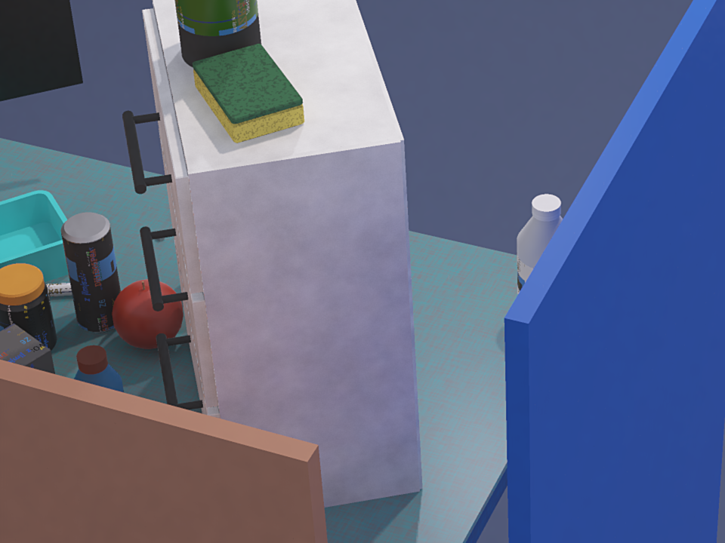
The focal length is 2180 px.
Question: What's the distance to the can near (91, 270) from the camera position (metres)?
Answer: 2.35 m

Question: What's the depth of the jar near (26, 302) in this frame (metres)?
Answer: 2.32 m

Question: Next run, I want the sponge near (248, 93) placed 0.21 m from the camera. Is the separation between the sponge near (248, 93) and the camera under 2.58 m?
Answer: yes

